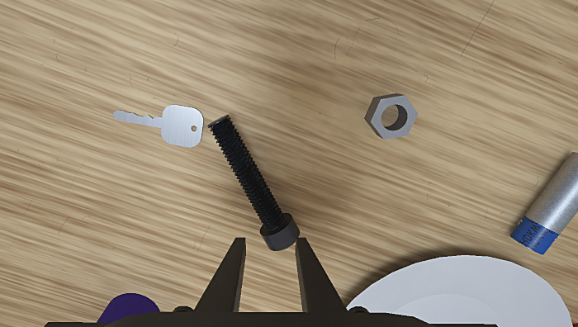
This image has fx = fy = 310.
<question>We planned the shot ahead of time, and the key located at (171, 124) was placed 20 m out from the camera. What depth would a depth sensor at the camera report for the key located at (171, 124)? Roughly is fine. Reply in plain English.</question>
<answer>Roughly 20 centimeters. The 20 m figure must have the wrong number or unit.</answer>
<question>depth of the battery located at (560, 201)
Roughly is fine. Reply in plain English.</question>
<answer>Roughly 22 centimeters.</answer>
